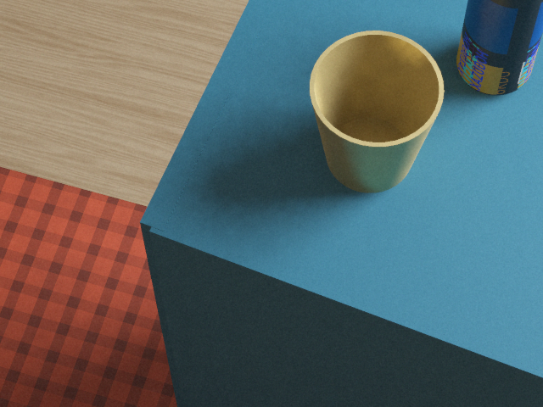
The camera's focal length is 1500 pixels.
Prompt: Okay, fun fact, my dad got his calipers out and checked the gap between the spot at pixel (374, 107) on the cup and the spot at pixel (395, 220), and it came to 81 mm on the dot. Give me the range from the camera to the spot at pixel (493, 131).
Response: around 1035 mm

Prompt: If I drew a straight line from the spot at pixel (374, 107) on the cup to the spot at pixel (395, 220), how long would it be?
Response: 81 mm

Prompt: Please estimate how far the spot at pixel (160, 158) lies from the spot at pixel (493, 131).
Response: around 1946 mm

